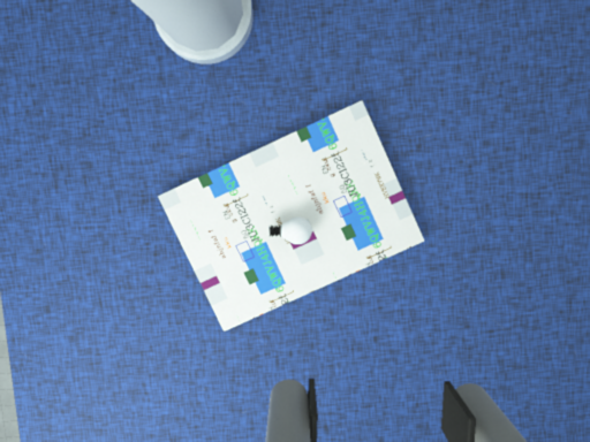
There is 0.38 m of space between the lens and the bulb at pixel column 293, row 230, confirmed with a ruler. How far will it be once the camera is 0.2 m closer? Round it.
Going by the figure you gave, it's 0.18 m.
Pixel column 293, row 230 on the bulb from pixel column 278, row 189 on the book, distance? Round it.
From pixel column 293, row 230 on the bulb to pixel column 278, row 189 on the book it is 0.04 m.
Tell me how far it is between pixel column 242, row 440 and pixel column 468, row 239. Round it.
As the crow flies, pixel column 242, row 440 to pixel column 468, row 239 is 0.26 m.
